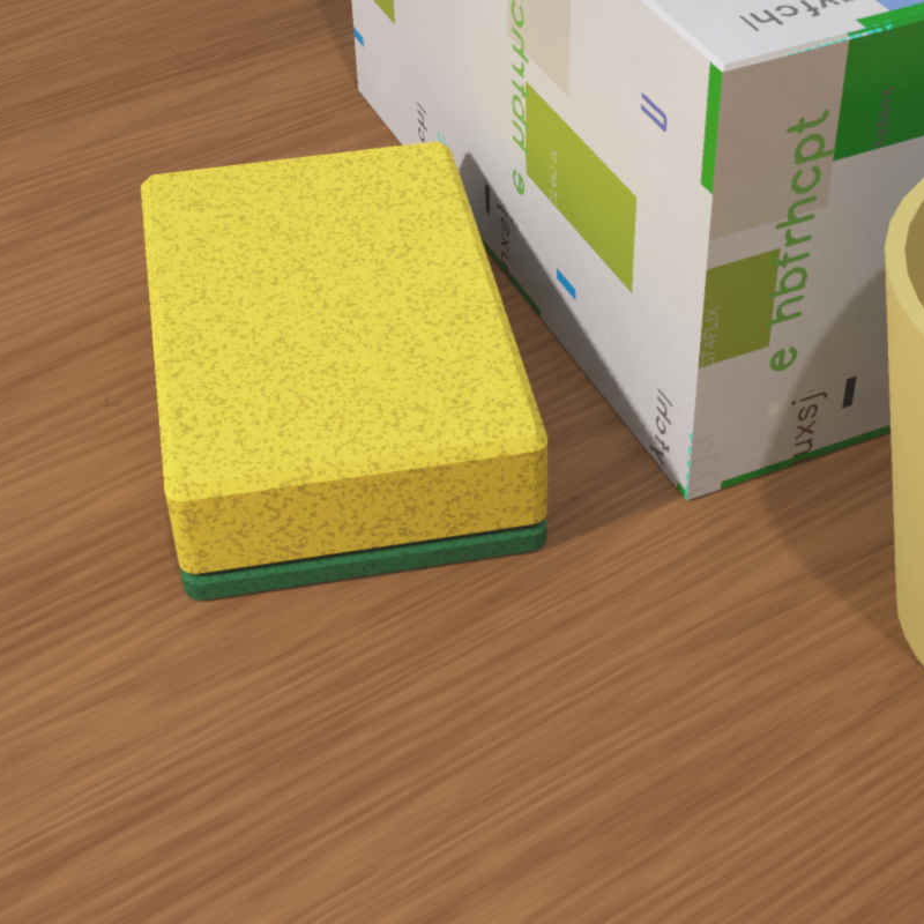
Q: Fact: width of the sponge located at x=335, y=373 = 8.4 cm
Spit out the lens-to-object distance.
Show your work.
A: Actual size = 8.4 cm (your figure)
Edges: (157, 390), (516, 345)
Size in pixels = √((516 - 157)² + (390 - 345)²) = 362 px
Focal length ≈ 1720 px
Distance from the camera = focal length × actual size / size in pixels = 1720 × 8.4 / 362 = 39.9 cm
